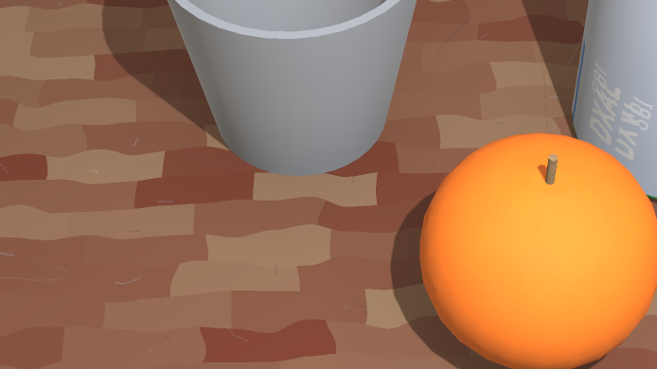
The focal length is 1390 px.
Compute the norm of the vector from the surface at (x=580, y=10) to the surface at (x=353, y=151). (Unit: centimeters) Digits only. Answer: 11.3
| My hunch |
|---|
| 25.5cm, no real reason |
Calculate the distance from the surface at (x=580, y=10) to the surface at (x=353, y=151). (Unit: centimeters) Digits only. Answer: 11.3
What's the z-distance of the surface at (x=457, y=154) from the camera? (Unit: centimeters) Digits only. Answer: 47.1
